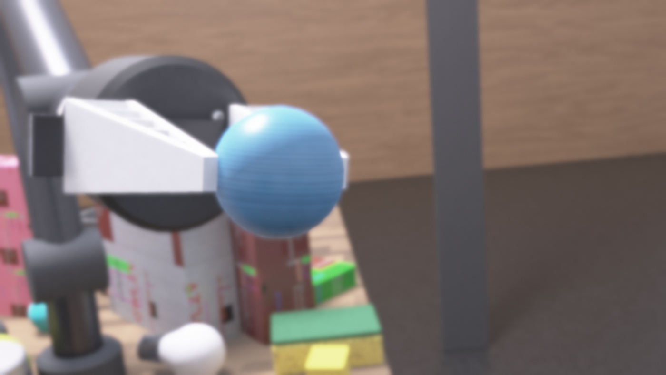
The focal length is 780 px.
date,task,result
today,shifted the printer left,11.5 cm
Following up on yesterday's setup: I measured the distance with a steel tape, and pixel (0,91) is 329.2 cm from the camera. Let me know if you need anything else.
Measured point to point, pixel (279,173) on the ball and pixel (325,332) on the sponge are 40.3 cm apart.
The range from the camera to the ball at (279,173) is 17.6 cm.
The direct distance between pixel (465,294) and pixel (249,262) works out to 120.4 cm.
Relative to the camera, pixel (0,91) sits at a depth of 329.2 cm.
